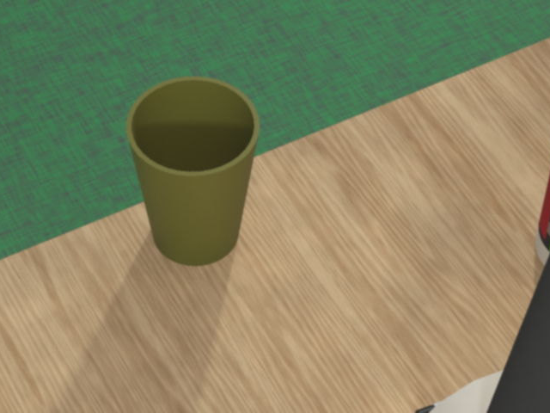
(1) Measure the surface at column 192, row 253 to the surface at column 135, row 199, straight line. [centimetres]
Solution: 113 cm.
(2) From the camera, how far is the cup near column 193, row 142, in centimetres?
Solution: 102.3 cm.
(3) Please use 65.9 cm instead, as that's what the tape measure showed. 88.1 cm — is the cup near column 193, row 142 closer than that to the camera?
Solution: Yes.
